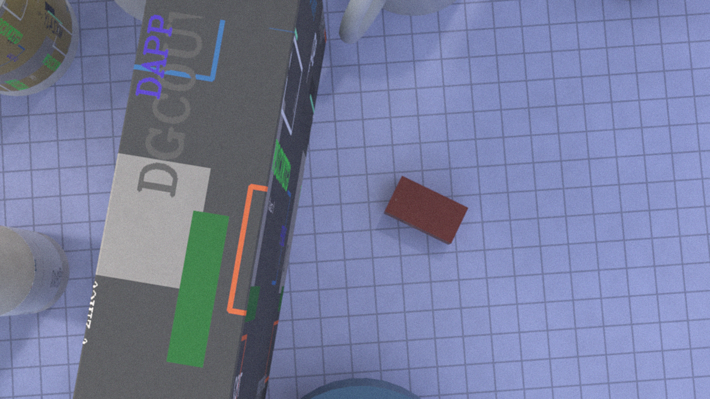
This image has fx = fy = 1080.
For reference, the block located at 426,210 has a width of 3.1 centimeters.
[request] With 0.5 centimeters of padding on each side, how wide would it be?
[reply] 4.1 centimeters
